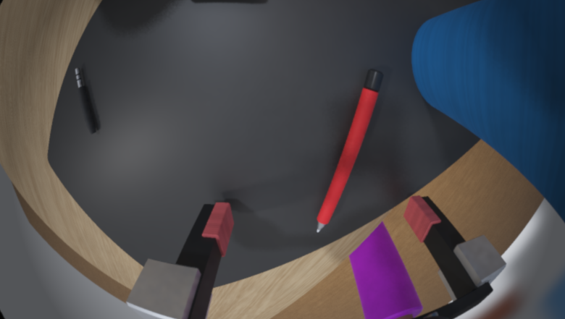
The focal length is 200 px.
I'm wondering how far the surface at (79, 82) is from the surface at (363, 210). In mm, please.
I get 203 mm.
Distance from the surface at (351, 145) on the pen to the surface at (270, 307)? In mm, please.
roughly 202 mm
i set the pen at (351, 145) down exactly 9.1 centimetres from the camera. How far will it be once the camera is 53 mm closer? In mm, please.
Going by the figure you gave, it's 38 mm.
